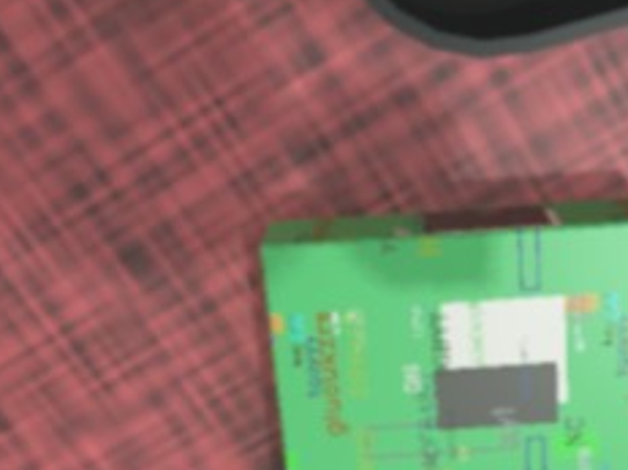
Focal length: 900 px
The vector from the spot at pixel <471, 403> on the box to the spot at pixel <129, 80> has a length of 114 mm.
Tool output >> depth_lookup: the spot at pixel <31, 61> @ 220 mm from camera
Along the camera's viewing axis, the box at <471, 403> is 216 mm out.
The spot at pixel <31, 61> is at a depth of 220 mm.
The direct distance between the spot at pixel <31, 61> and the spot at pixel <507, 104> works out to 114 mm.
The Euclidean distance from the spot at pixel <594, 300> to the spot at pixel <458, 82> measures 60 mm.
